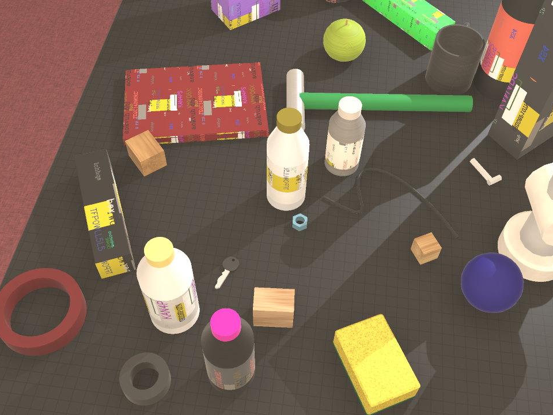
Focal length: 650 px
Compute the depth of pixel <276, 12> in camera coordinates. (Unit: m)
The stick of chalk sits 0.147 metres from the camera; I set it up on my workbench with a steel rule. 1.115 metres.
